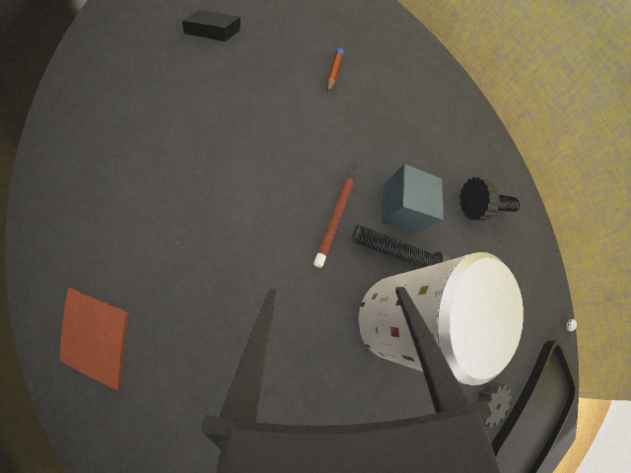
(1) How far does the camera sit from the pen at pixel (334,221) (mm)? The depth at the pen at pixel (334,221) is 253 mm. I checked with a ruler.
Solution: 253 mm
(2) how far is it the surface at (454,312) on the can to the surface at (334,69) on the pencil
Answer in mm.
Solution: 344 mm
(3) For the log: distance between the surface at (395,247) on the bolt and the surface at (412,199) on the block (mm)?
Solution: 50 mm
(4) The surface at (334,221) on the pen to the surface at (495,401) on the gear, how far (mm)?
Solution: 311 mm
